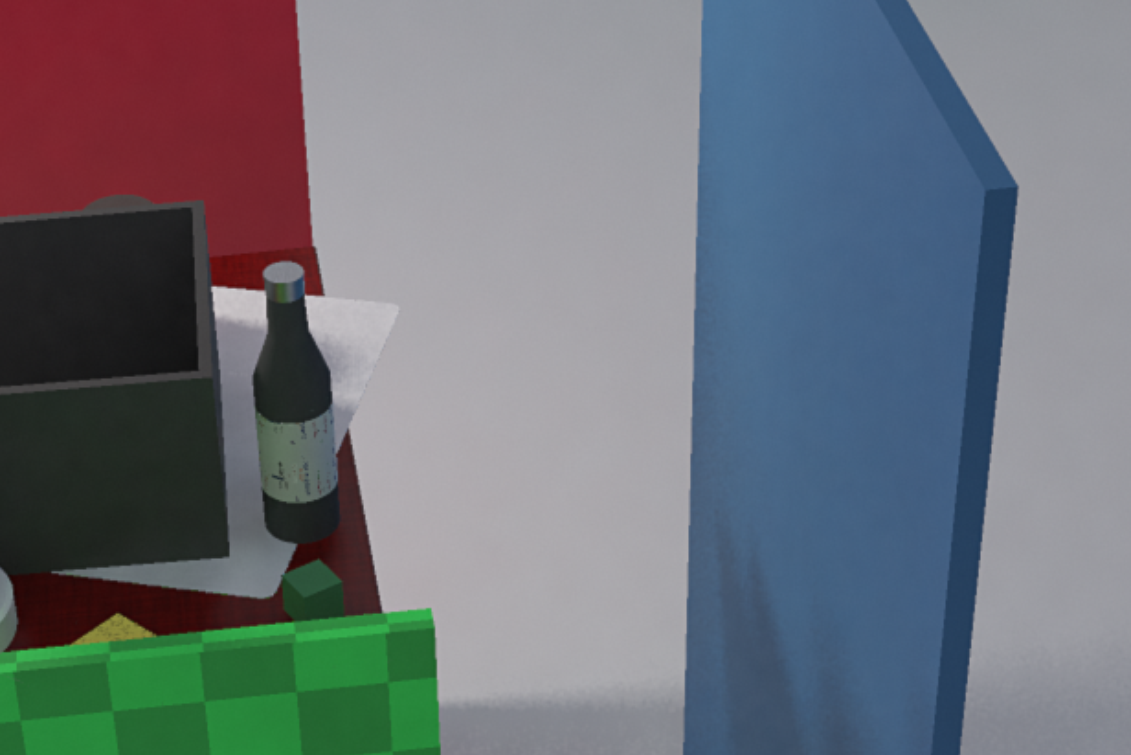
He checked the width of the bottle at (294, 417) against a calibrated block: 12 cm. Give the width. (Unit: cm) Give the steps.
Physical size ~ 12.0 cm (your figure)
Answer: 12.0 cm
